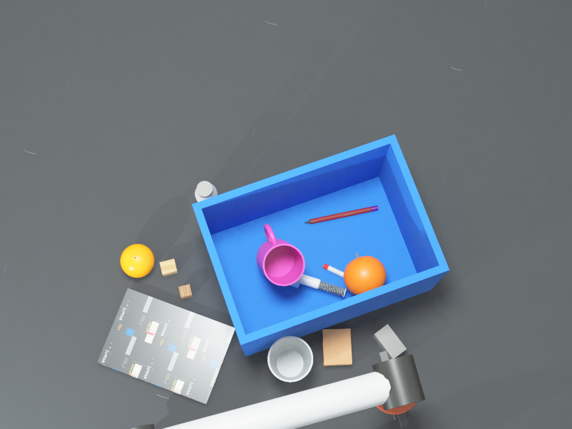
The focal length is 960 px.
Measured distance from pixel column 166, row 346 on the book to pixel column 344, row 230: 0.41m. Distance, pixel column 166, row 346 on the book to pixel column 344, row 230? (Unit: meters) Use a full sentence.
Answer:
Between pixel column 166, row 346 on the book and pixel column 344, row 230, the distance is 0.41m.
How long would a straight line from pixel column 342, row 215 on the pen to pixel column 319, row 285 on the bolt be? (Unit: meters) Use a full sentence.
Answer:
A string stretched from pixel column 342, row 215 on the pen to pixel column 319, row 285 on the bolt would measure 0.15m.
